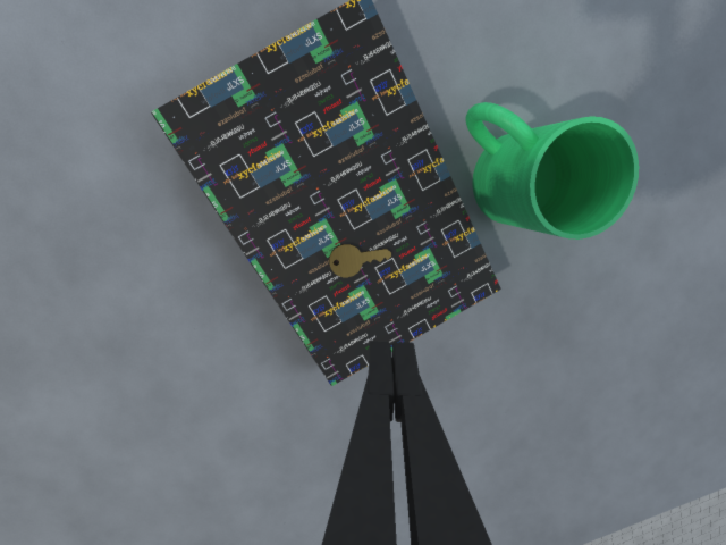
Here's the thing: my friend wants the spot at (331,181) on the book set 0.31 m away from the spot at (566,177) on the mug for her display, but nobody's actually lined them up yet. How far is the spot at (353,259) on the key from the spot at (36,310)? 0.22 m.
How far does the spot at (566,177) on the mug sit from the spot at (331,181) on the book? 0.173 m.
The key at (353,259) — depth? 0.248 m.
